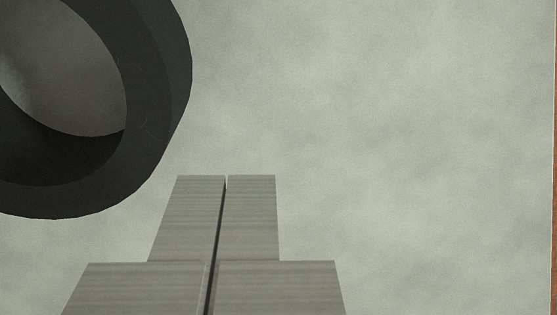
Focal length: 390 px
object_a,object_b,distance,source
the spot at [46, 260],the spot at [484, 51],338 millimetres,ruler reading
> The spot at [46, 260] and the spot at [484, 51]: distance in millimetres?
338
